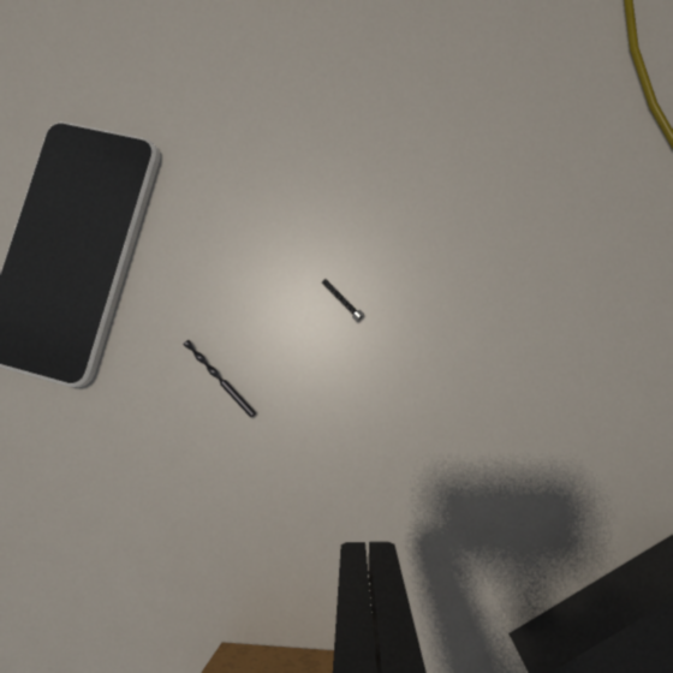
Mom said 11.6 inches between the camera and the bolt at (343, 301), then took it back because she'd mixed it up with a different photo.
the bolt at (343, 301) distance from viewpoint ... 10.8 inches
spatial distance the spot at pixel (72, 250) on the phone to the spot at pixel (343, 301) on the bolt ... 6.3 inches
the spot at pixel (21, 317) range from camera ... 11.4 inches
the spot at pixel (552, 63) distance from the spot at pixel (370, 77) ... 4 inches
